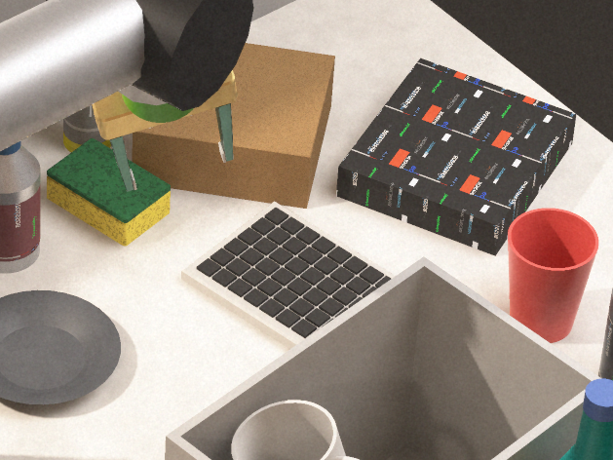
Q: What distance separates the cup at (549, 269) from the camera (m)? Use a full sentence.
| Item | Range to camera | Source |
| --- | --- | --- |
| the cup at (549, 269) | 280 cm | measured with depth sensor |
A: The camera is separated from the cup at (549, 269) by 2.8m.
